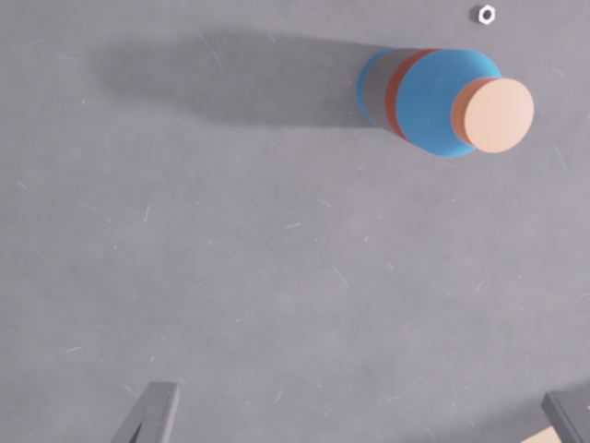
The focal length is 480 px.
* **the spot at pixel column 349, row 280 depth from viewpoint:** 366 mm
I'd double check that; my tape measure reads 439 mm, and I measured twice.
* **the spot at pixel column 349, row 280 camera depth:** 439 mm
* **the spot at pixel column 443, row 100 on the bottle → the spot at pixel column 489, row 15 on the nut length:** 166 mm
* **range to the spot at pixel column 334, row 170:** 401 mm
